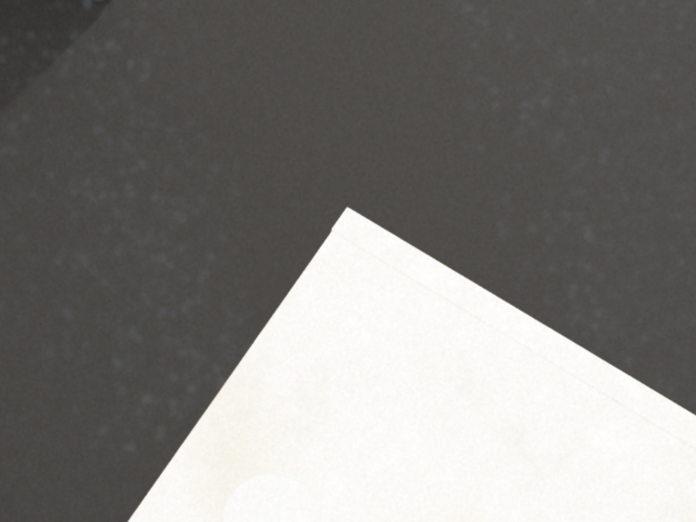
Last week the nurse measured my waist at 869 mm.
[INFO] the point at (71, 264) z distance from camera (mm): 1159
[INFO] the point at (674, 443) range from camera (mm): 865
